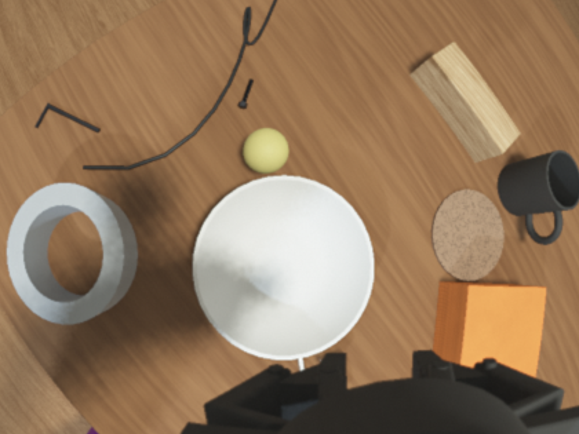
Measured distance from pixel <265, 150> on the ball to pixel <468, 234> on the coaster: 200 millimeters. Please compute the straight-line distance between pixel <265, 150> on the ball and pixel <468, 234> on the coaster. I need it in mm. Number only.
200

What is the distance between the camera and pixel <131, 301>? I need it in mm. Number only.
261

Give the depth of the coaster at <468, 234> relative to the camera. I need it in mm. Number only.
313

